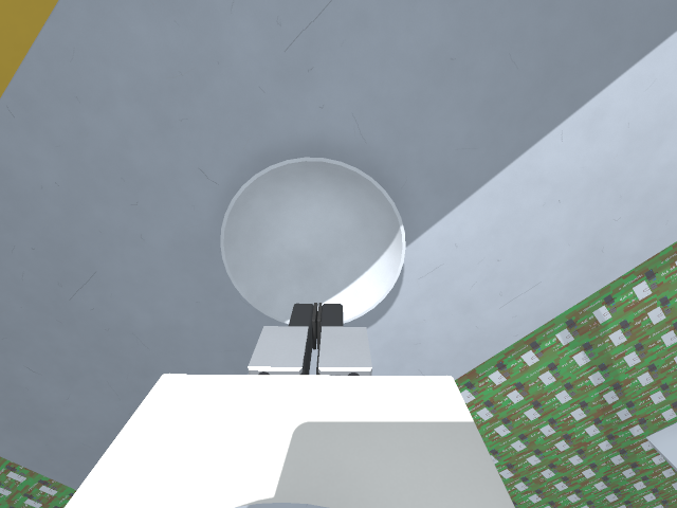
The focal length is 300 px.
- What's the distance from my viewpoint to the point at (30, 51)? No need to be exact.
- about 25 centimetres
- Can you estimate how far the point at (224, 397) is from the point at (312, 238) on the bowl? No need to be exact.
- about 22 centimetres
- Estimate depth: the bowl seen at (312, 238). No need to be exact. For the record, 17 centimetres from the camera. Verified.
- 17 centimetres
